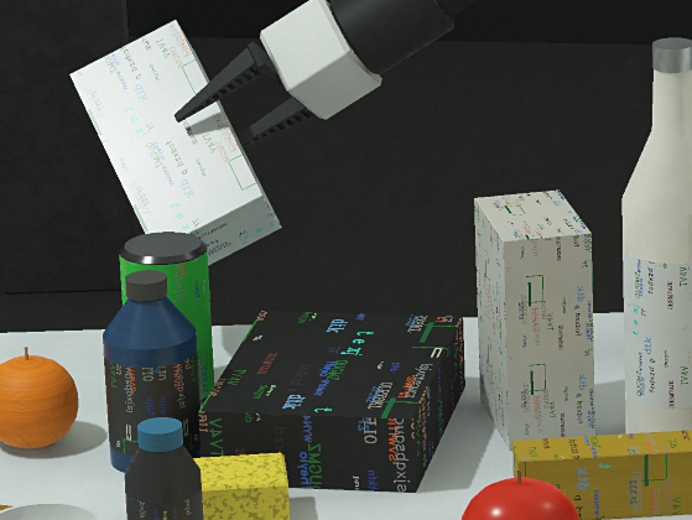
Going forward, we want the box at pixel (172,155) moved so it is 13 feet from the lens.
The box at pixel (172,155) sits 10 feet from the camera.
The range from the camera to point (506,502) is 9 feet.
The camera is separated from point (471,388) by 10 feet.
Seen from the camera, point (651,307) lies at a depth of 9 feet.
